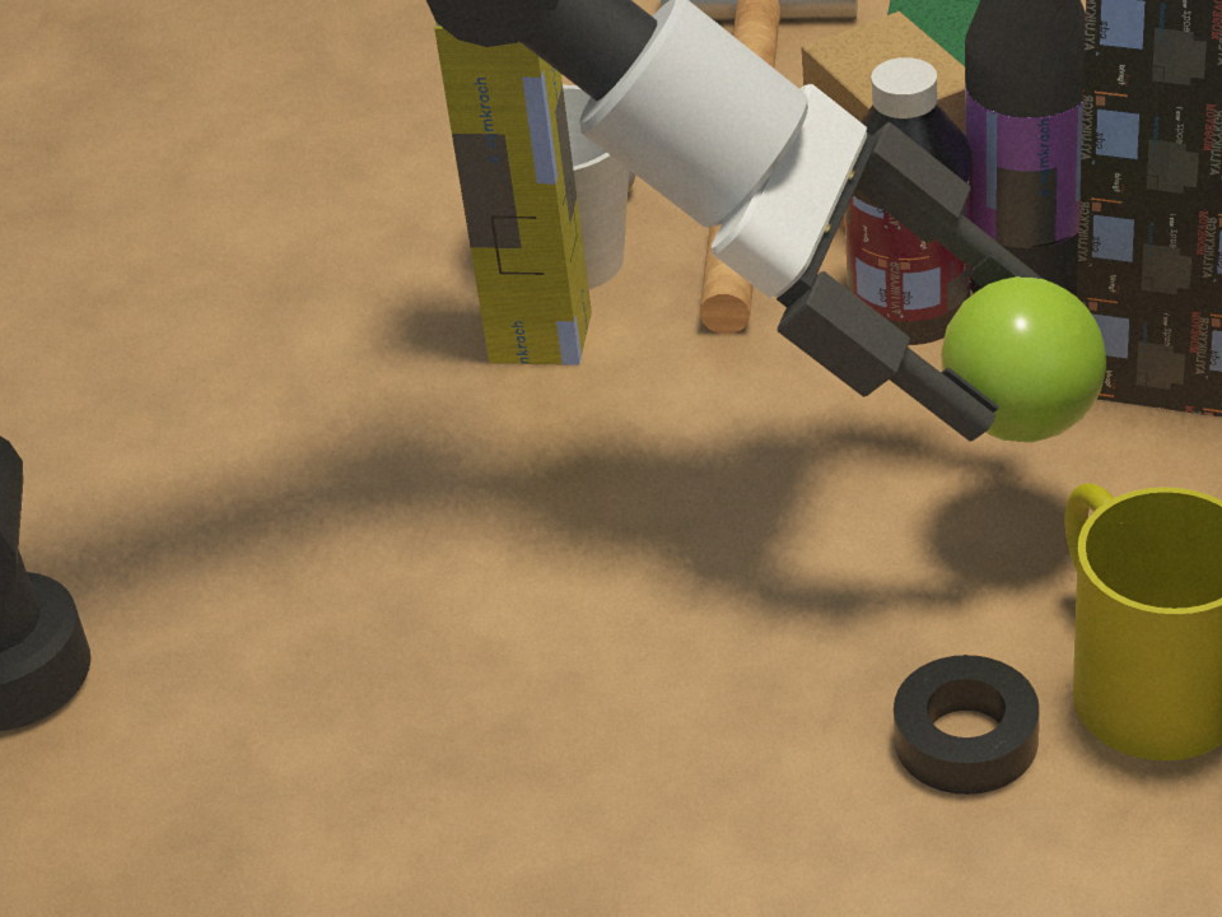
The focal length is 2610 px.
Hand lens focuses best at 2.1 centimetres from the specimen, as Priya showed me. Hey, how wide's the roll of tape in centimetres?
About 6 centimetres across.
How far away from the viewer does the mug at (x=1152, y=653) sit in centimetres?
The mug at (x=1152, y=653) sits about 102 centimetres away.
